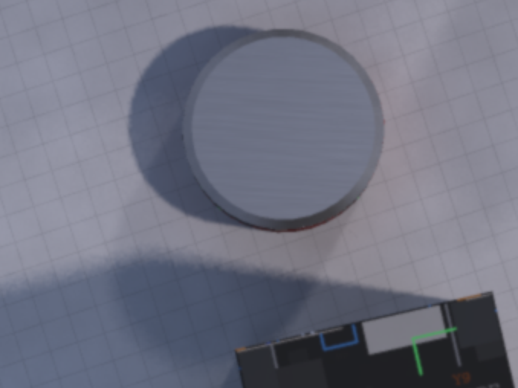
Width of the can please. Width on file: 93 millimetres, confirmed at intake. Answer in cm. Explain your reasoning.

Actual size = 9.3 cm (given)
Answer: 9.3 cm
